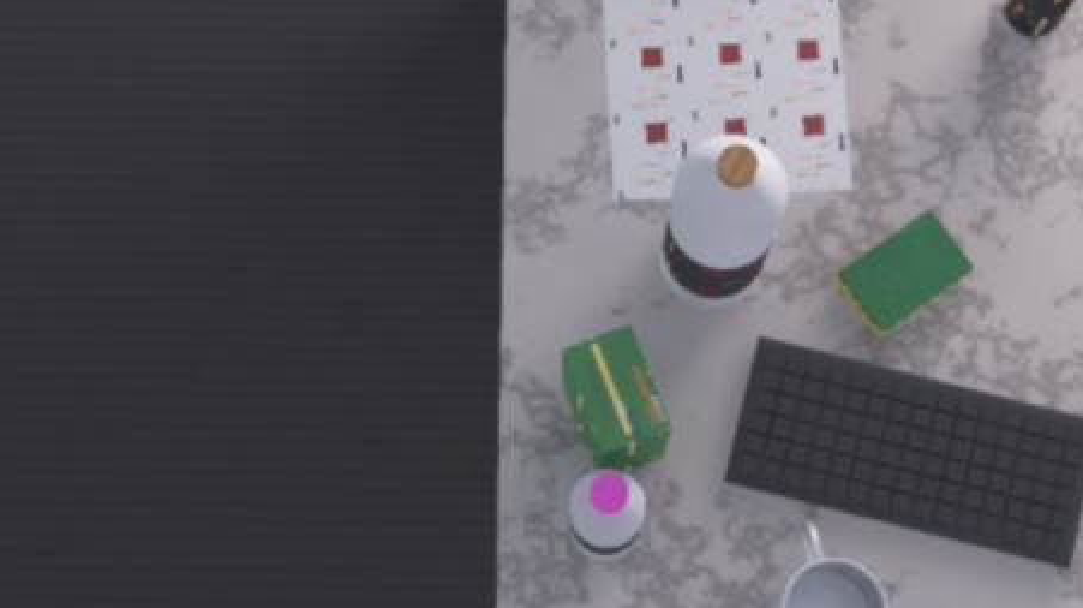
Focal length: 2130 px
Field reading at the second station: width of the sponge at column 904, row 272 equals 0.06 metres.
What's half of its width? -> 0.03 metres
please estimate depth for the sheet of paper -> Roughly 1.72 metres
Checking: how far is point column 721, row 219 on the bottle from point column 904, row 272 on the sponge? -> Roughly 0.26 metres
